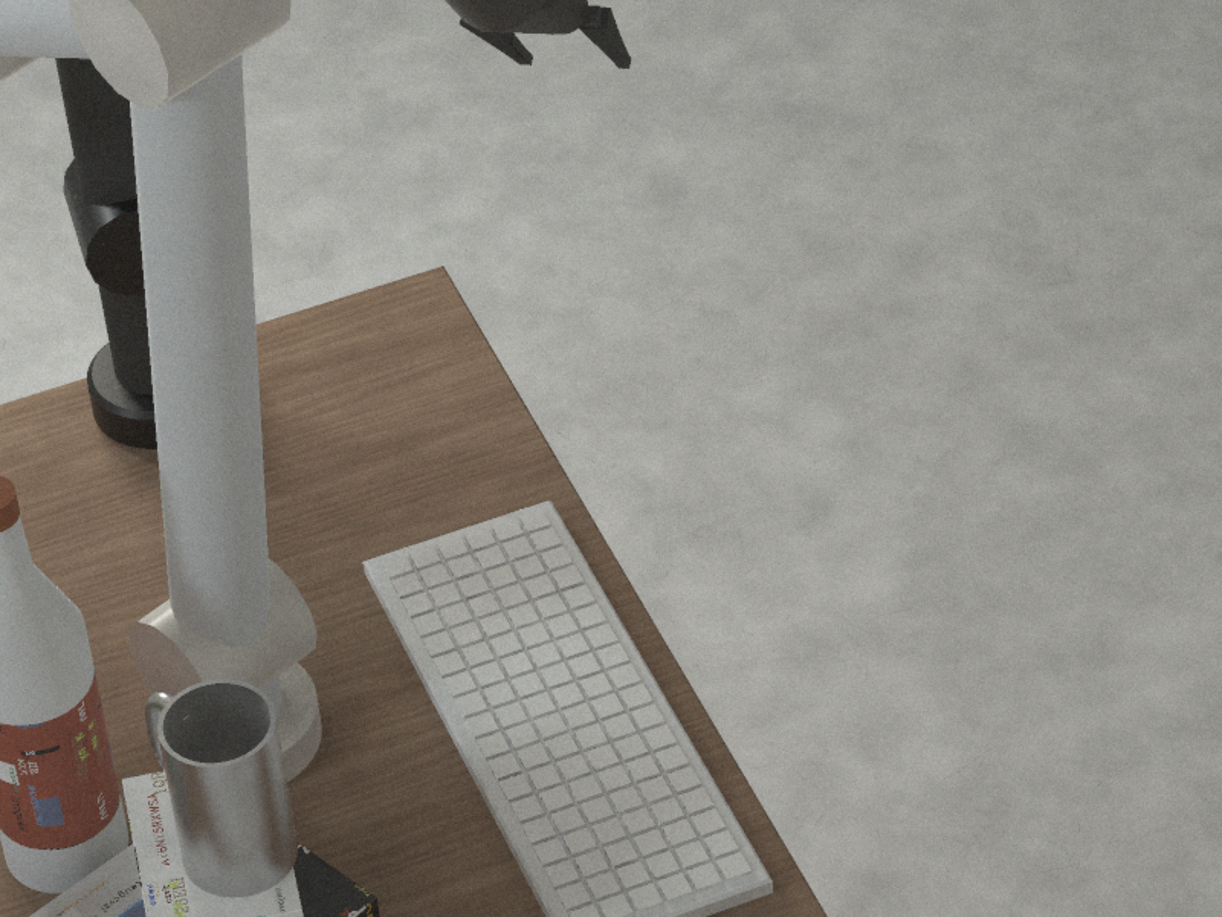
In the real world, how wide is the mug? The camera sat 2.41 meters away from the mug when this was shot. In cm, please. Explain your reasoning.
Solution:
Distance ≈ 241.0 cm, as given
Endpoints: (171, 801), (284, 775)
Apparent size = √((284 − 171)² + (801 − 775)²) = 116 px
Focal length ≈ 4370 px
Real size = distance × apparent size ÷ focal length = 241.0 × 116 ÷ 4370 = 6.4 cm
